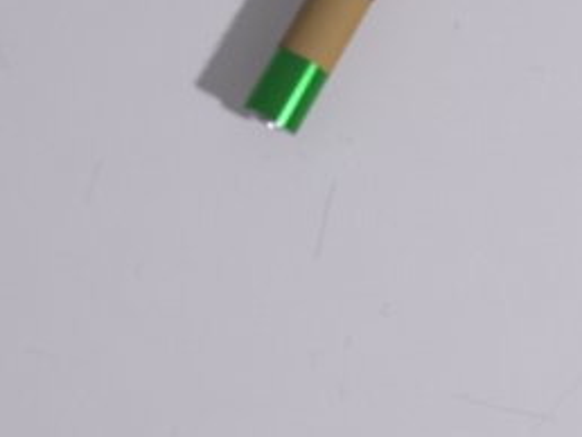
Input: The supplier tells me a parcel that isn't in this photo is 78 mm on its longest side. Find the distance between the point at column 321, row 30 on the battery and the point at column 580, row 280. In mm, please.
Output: about 84 mm
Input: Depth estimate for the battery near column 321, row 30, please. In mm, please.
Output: about 224 mm
